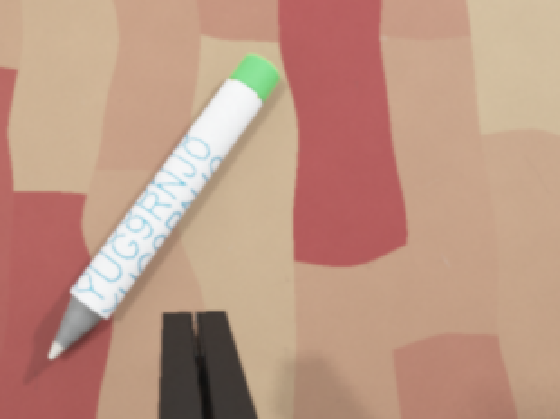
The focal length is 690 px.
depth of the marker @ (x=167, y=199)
Roughly 10.1 inches
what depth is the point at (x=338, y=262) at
Roughly 10.9 inches
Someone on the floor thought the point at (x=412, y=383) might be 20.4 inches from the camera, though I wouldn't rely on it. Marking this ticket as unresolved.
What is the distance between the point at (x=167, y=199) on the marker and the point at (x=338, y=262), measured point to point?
Roughly 2.8 inches
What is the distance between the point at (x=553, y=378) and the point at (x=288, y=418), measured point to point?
Roughly 3.8 inches
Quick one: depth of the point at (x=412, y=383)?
Roughly 10.8 inches
